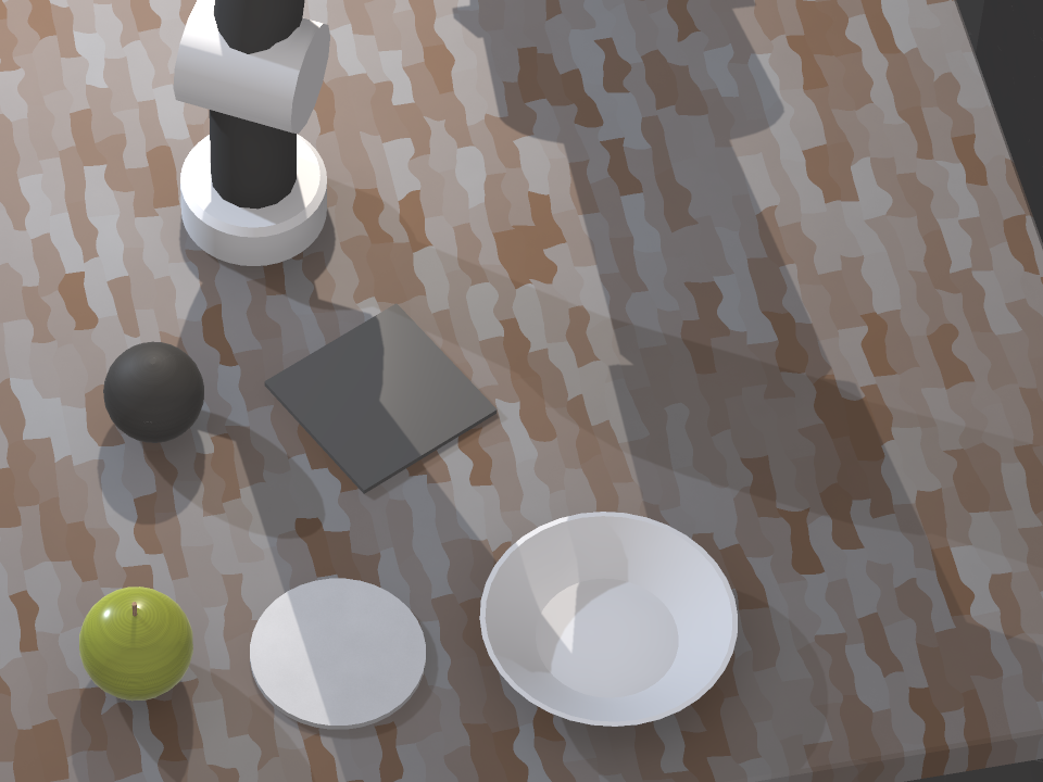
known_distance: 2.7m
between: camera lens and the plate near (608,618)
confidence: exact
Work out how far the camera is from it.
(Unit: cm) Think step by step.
Depth ~ 270.0 cm (your figure)
There's nothing to calculate: the depth is 270.0 cm.
